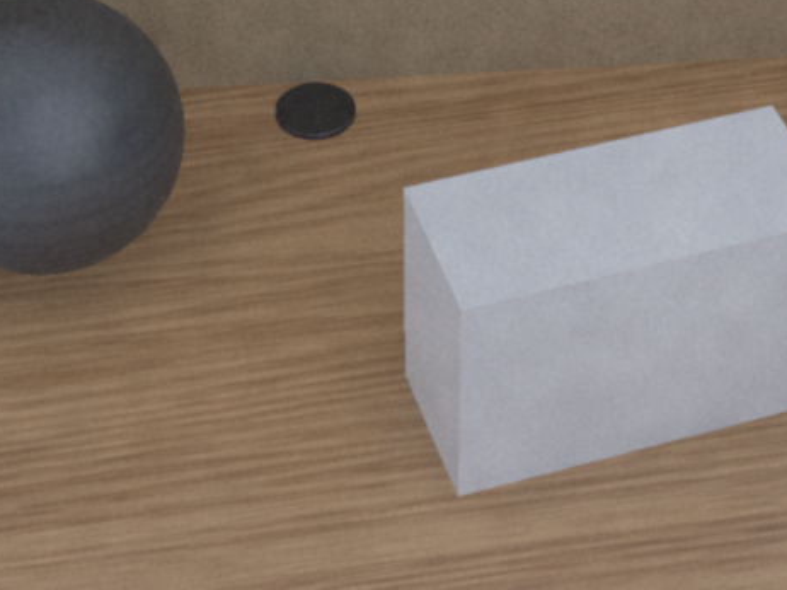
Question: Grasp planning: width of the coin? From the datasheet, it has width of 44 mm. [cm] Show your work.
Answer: Physical size = 4.4 cm (from the question)
So the width is 4.4 cm.
